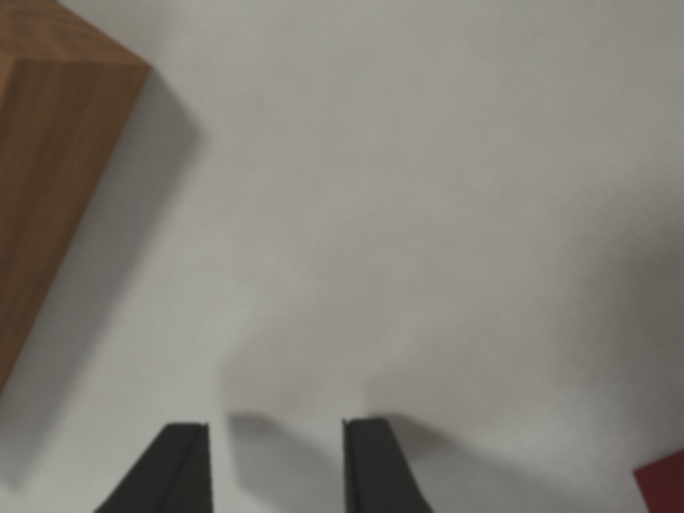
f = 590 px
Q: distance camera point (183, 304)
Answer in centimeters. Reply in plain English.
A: Somewhere near 12.7 cm.
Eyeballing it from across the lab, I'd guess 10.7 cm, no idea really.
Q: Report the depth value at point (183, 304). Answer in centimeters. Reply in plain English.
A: I'd estimate 12.7 cm.
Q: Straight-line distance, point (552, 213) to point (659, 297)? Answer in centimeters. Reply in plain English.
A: Straight line: 2.4 cm.
